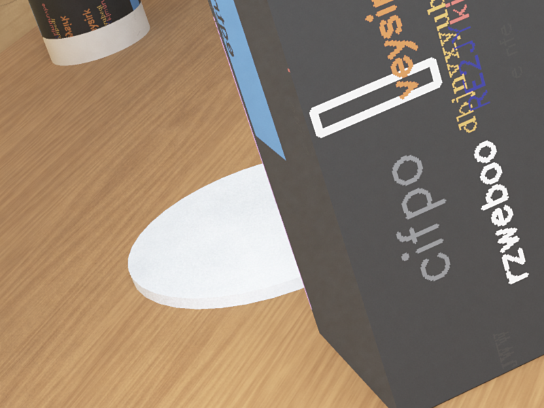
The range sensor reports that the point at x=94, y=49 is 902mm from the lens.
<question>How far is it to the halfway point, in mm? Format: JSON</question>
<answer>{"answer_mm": 451}</answer>
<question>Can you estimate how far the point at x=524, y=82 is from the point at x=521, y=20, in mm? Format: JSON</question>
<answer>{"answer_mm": 19}</answer>
